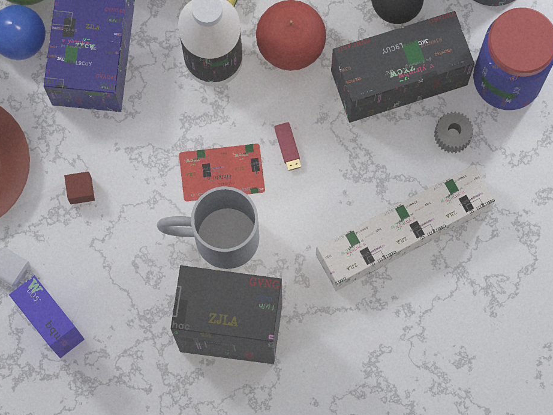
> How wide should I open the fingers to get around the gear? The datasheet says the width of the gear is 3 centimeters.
3 centimeters.
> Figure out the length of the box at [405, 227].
Roughly 15 centimeters.
